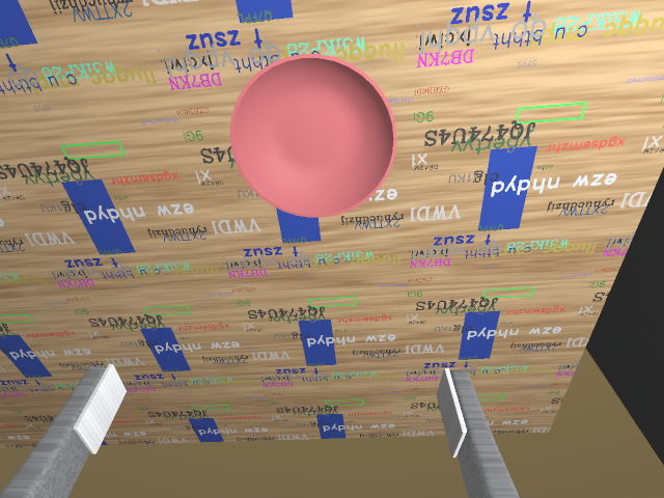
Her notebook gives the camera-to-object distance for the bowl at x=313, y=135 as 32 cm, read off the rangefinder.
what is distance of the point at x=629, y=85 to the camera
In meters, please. 0.297
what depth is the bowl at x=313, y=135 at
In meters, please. 0.32
